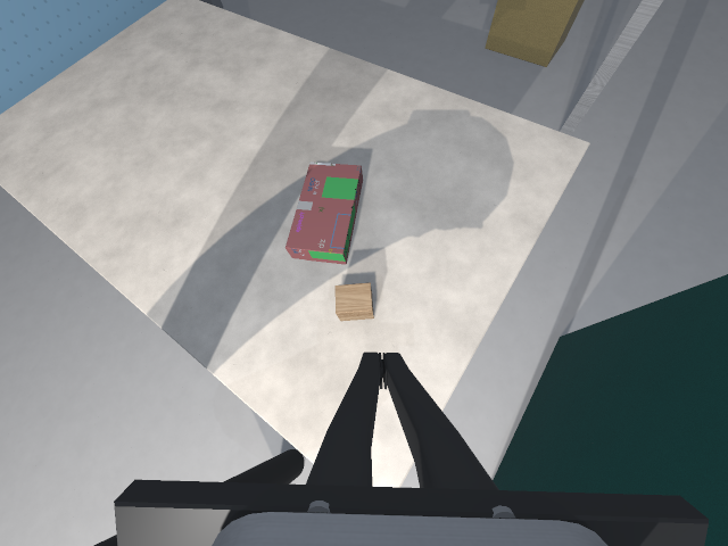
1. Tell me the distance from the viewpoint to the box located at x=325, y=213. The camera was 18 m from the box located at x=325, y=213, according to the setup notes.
About 17.9 inches, going by the photo. Is 18 m a typo?
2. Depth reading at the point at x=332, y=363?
Approx. 15.9 inches.
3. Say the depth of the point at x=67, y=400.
Approx. 46.4 inches.
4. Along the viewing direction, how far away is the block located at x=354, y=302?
Approx. 15.3 inches.
